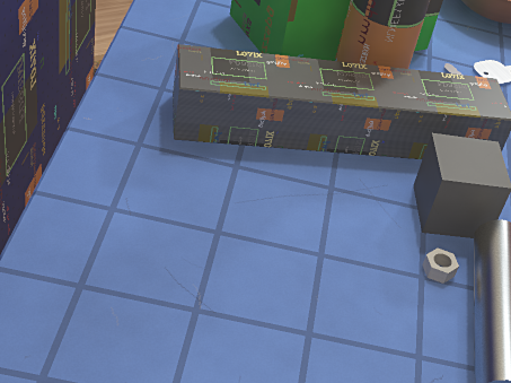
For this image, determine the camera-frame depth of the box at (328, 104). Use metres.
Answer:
0.515 meters.
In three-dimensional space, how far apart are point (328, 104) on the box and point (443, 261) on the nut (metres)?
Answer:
0.111 meters.
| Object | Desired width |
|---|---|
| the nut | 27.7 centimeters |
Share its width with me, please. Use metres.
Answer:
0.018 meters.
